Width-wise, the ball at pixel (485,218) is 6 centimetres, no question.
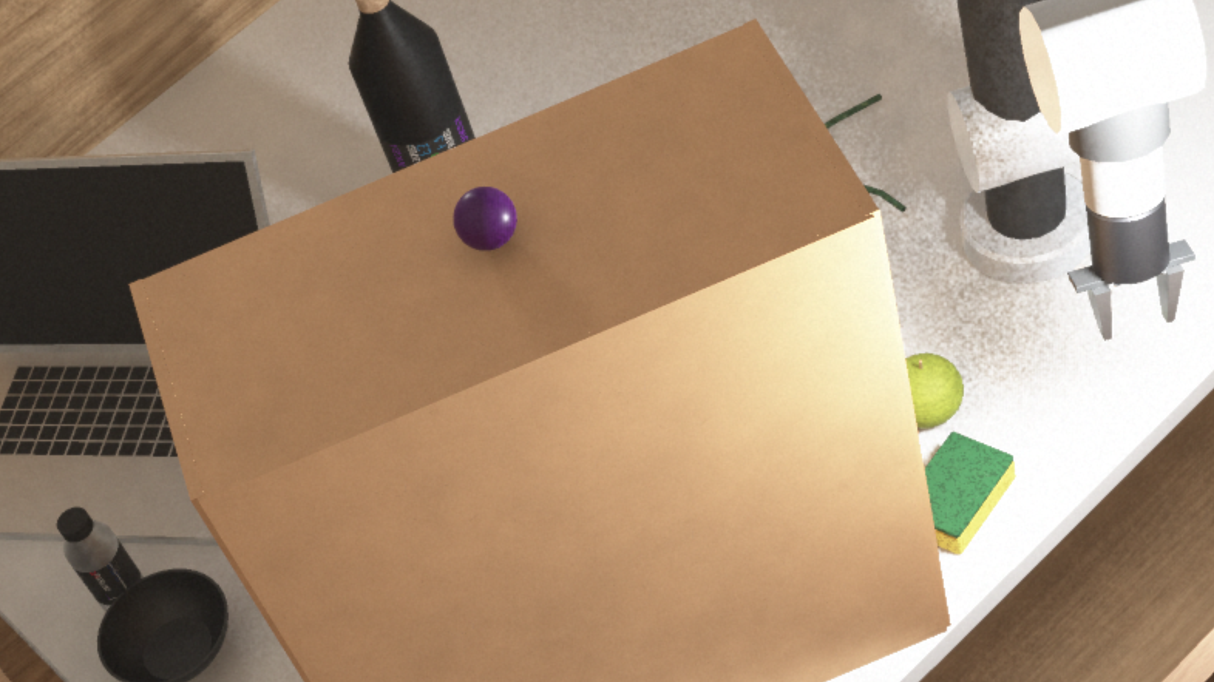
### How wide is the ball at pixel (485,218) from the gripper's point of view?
6 centimetres

